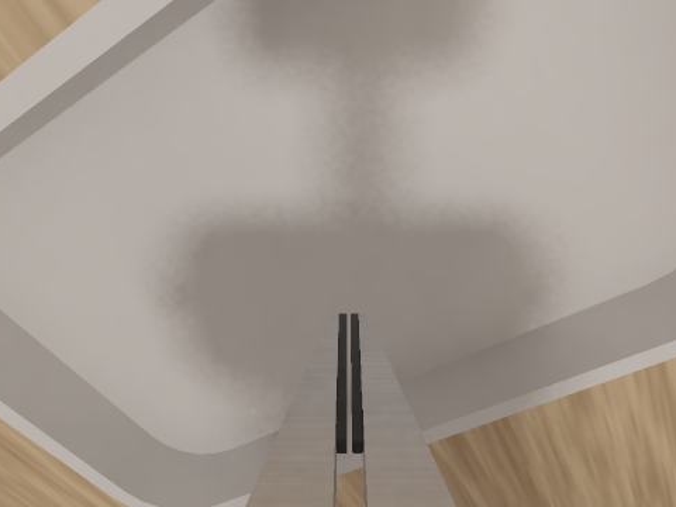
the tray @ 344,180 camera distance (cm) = 13
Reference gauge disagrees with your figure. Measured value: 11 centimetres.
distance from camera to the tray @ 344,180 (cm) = 11
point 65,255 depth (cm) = 12
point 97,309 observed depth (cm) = 13
